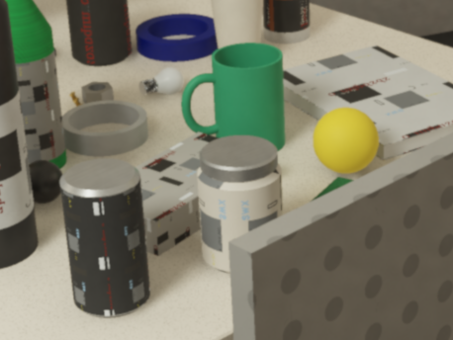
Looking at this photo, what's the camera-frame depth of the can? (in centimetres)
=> approx. 110 centimetres
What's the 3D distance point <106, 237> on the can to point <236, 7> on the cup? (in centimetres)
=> approx. 54.3 centimetres
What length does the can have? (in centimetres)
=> approx. 13.3 centimetres
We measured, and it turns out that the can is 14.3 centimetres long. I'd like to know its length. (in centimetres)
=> 14.3 centimetres
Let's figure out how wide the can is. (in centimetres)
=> approx. 7 centimetres
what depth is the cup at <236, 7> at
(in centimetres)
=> approx. 169.2 centimetres
